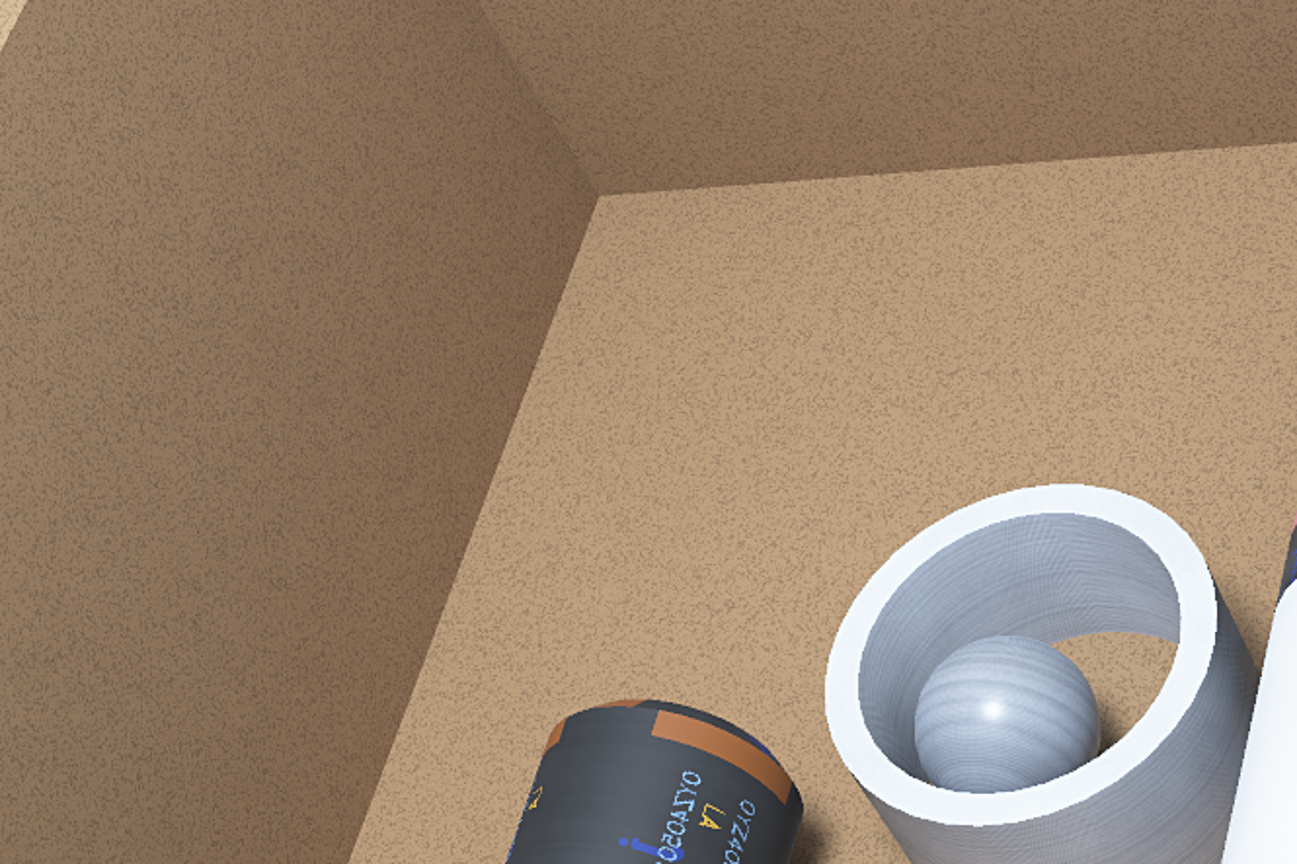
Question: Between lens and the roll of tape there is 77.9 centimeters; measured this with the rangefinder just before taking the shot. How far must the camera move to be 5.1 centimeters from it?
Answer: 72.8 centimeters

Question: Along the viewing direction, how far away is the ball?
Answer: 81 centimeters

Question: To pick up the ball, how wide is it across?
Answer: 4.6 centimeters

